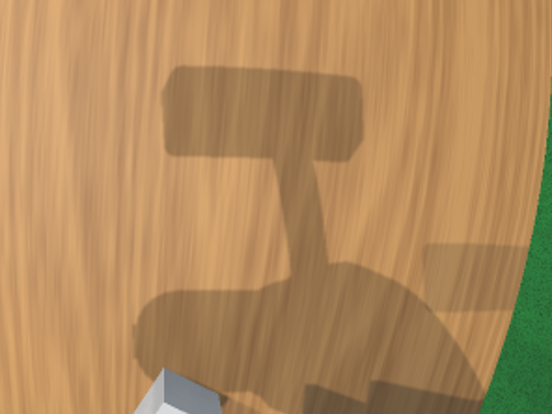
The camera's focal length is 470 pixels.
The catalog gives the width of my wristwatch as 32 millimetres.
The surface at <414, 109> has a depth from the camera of 203 millimetres.
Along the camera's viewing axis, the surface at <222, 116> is 184 millimetres out.
